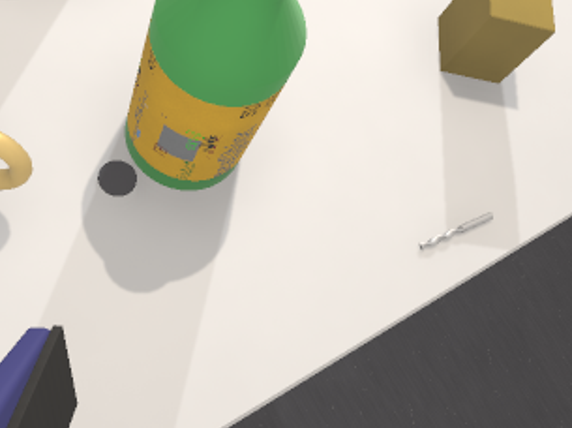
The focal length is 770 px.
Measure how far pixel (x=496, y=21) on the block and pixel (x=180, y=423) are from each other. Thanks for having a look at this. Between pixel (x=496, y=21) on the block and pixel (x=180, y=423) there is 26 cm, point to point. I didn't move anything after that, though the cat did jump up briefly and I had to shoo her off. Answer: The answer is 26 cm.
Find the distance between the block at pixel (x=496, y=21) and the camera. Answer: 41 cm.
